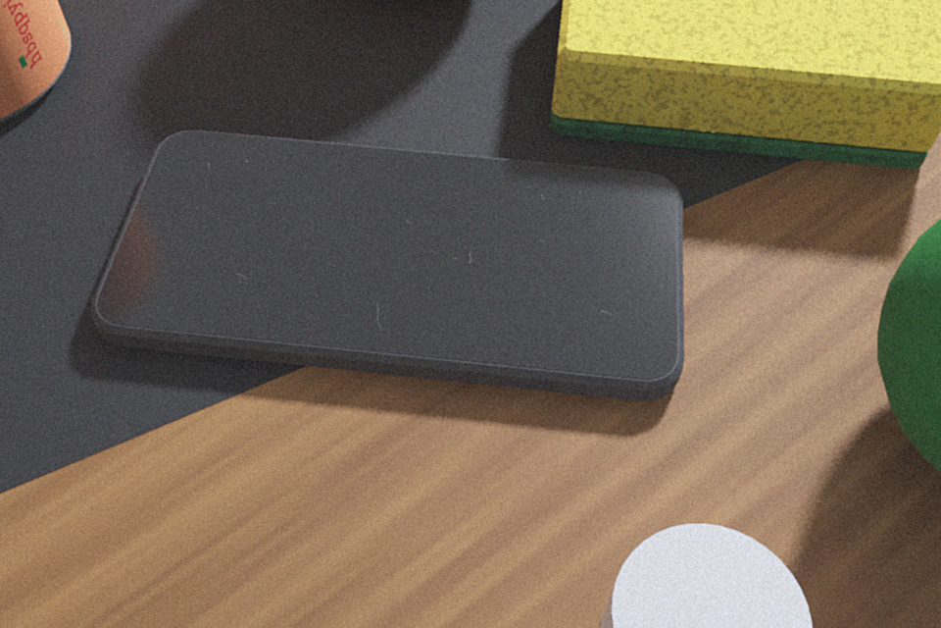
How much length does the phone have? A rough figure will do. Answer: roughly 6 inches
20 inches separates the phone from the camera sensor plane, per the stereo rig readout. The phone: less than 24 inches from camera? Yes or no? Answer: yes
